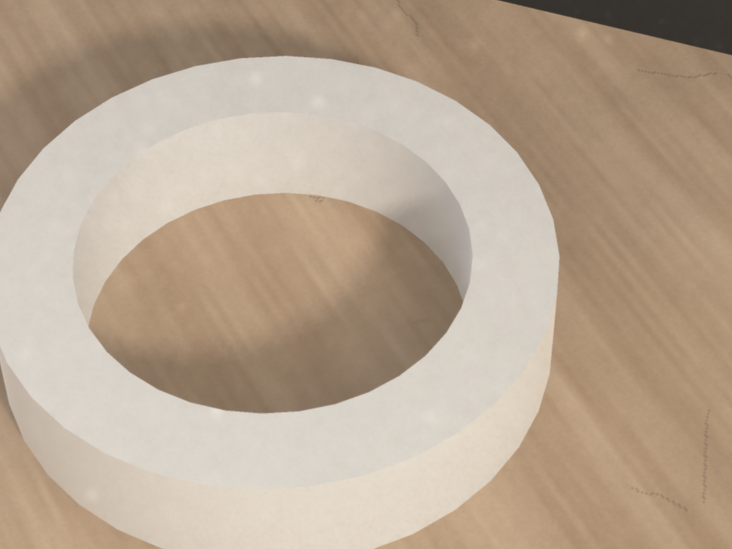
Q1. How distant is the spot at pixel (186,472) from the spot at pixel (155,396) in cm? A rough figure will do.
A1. approximately 2 cm

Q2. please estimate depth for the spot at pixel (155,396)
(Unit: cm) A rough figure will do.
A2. approximately 38 cm

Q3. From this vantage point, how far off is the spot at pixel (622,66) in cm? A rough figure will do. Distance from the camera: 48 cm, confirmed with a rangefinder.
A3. 48 cm

